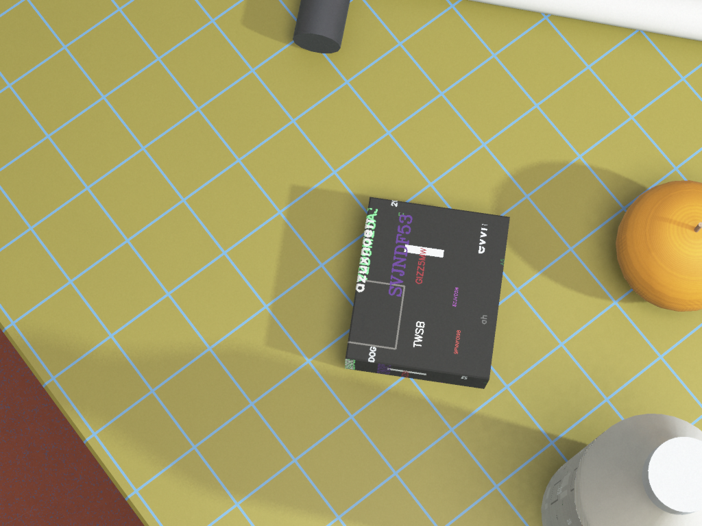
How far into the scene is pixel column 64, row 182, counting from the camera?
Close to 83.5 cm.

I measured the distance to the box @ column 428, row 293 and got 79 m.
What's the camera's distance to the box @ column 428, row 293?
I think there's been a mix-up: it looks like 79 cm, not 79 m.

